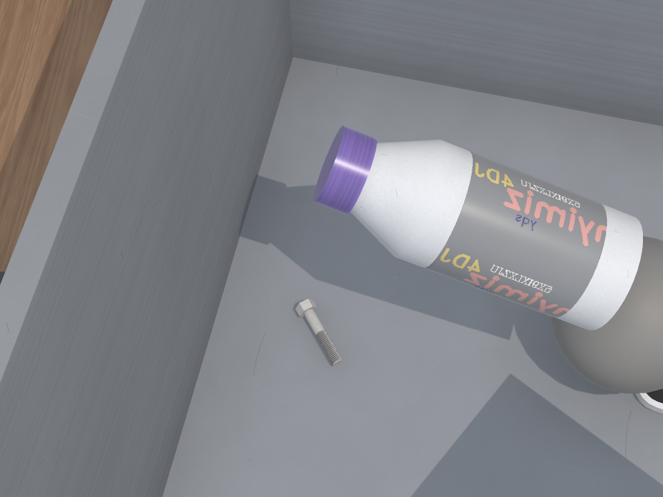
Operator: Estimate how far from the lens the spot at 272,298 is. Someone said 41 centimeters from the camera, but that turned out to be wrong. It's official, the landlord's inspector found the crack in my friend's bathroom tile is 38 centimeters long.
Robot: 50 centimeters
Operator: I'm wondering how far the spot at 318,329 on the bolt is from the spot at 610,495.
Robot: 14.4 centimeters
